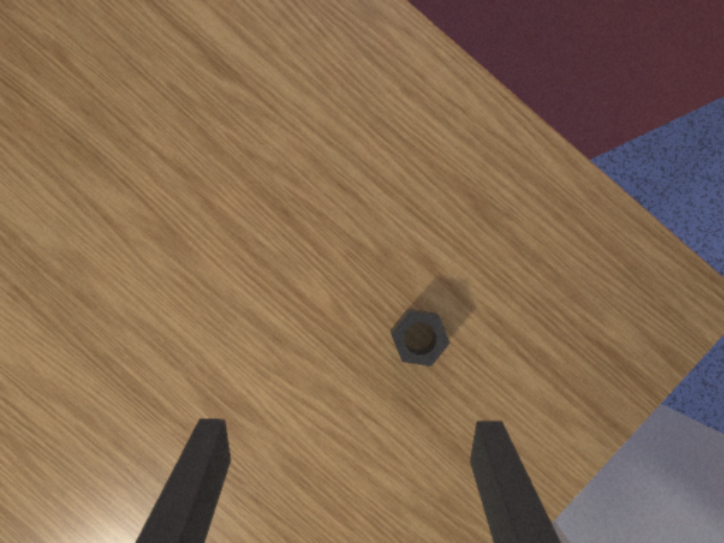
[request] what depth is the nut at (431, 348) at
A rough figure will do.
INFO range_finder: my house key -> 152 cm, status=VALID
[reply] 28 cm
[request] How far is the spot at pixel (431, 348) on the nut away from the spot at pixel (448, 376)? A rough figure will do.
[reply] 3 cm
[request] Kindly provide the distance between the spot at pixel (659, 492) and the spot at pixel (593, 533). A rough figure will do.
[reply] 13 cm
